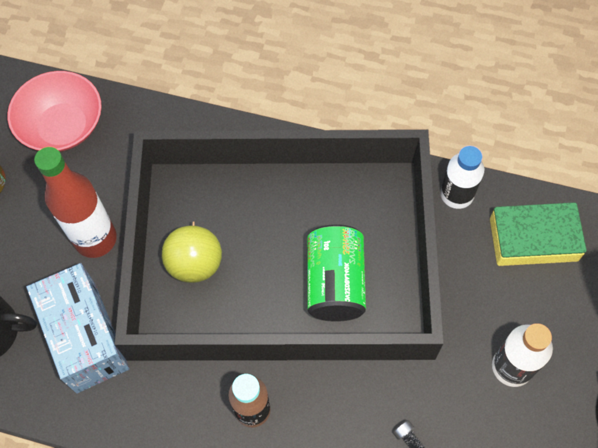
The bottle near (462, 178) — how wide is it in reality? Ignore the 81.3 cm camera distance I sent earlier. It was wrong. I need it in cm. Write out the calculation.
Depth ≈ 112.5 cm
Edges: (446, 171), (479, 182)
Size in the image = sqrt((479 - 446)^2 + (182 - 171)^2) = 35 px
Focal length ≈ 850 px
Physical size = depth * size in the image / focal length = 112.5 * 35 / 850 = 4.6 cm
